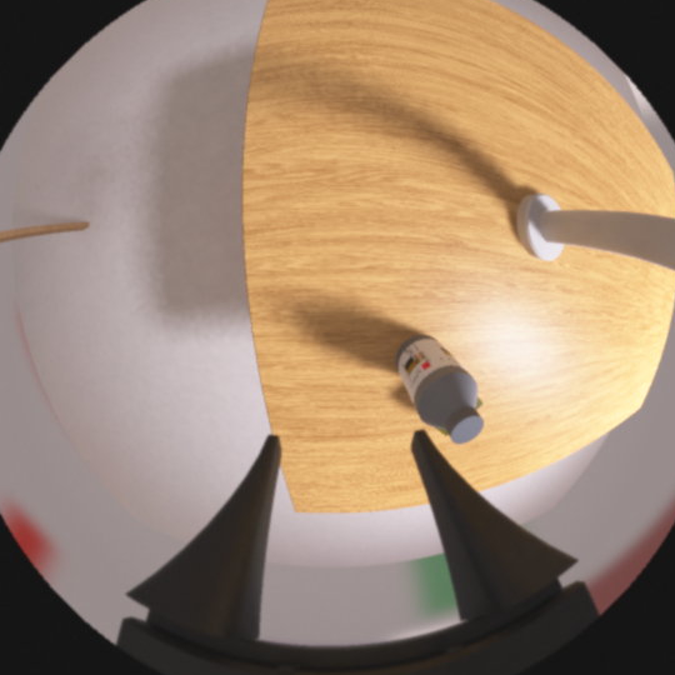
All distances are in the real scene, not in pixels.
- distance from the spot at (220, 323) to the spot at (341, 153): 1186 mm
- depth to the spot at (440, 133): 182 mm
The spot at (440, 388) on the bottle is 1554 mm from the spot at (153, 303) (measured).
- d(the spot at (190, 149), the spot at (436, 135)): 1357 mm
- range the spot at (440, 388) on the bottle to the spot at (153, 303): 1554 mm
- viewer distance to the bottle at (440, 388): 182 mm
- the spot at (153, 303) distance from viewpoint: 1138 mm
